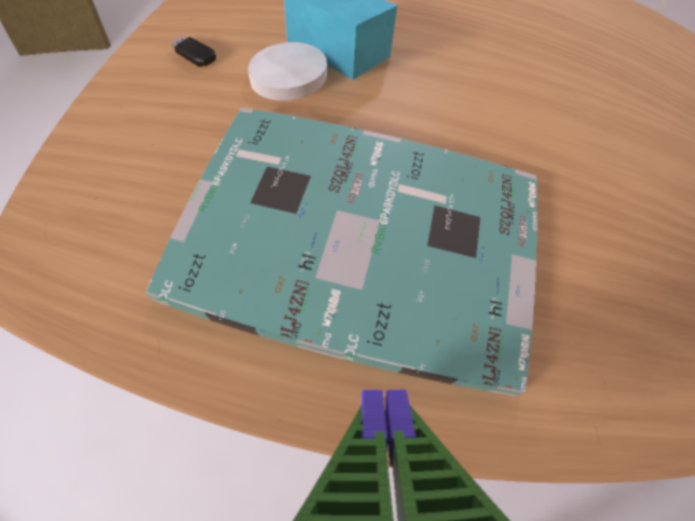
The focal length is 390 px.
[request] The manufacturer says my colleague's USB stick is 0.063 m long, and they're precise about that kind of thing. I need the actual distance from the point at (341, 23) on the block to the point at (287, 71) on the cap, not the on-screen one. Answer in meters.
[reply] Roughly 0.049 m
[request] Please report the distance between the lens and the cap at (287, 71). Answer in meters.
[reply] Roughly 0.247 m
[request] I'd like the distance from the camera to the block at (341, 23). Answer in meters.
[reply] Roughly 0.225 m
